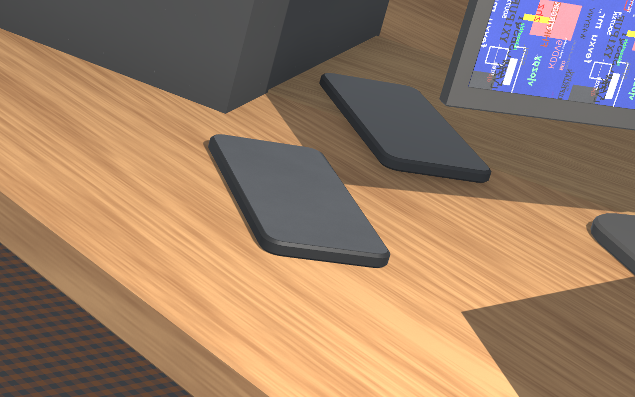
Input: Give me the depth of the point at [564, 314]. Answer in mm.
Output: ~835mm.
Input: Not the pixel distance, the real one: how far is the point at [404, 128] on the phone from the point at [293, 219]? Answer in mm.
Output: ~206mm.
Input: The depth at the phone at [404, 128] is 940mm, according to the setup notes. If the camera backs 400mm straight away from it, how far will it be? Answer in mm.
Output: 1340mm.
